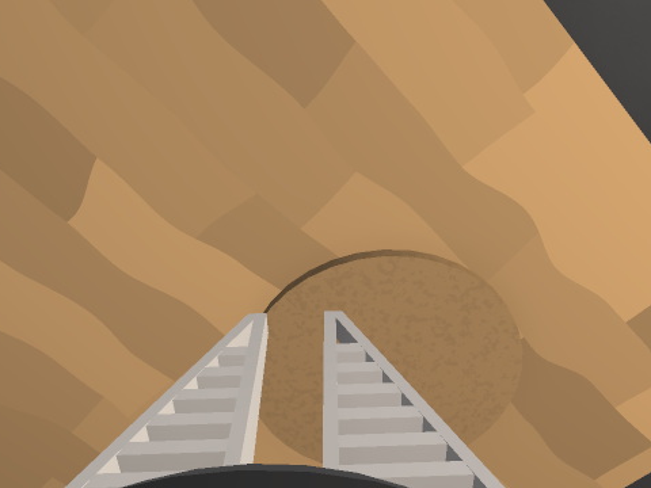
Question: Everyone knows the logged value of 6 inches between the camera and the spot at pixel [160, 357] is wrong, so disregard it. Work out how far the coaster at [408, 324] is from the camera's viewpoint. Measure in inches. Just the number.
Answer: 7.4

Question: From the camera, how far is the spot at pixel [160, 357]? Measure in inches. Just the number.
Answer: 7.7

